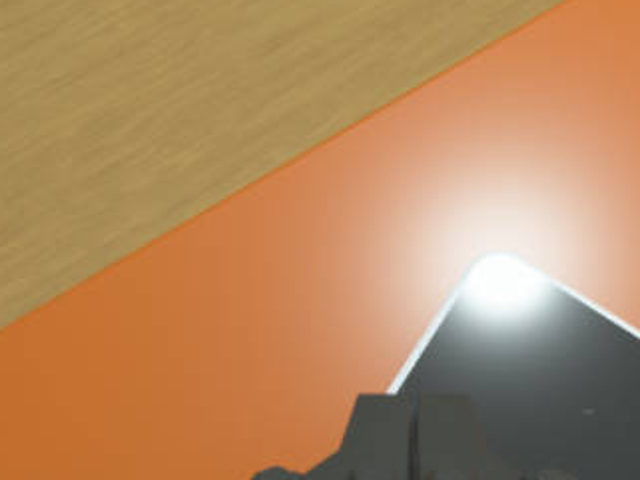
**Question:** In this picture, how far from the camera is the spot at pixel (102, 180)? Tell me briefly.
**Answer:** Around 919 mm.

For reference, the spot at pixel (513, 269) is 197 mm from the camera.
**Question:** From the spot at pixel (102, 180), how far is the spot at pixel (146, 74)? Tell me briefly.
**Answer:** 150 mm

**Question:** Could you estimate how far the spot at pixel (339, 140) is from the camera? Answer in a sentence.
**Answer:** That's 220 mm.

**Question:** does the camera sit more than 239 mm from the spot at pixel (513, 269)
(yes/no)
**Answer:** No.

